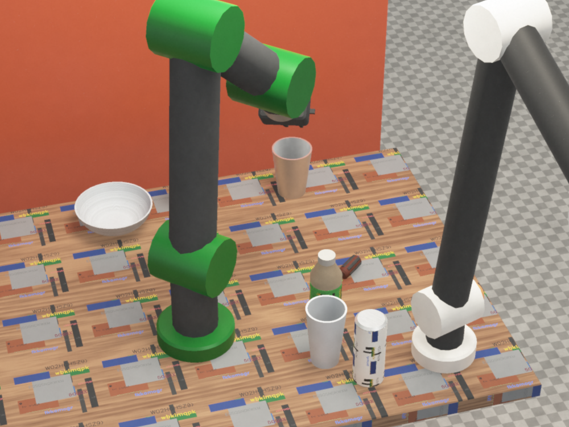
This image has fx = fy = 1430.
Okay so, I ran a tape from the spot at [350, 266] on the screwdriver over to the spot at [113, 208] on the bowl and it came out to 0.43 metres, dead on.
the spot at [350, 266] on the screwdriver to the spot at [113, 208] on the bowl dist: 0.43 metres
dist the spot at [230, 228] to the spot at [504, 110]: 0.7 metres
